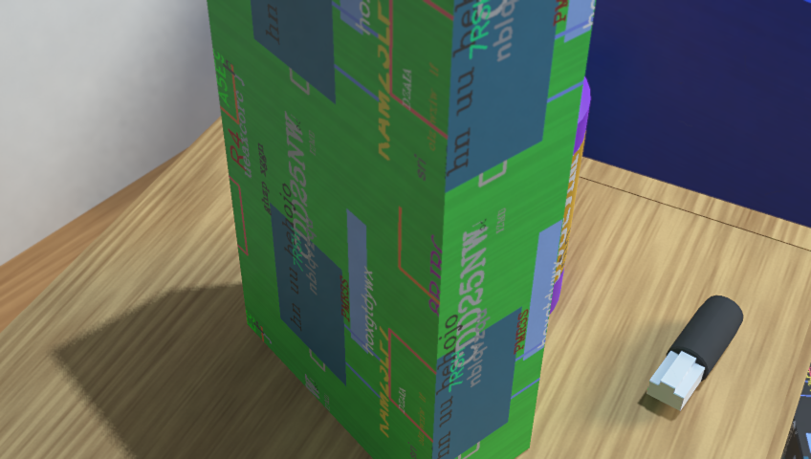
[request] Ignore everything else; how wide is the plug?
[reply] approximately 0.014 meters
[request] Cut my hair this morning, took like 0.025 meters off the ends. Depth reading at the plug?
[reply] approximately 0.353 meters
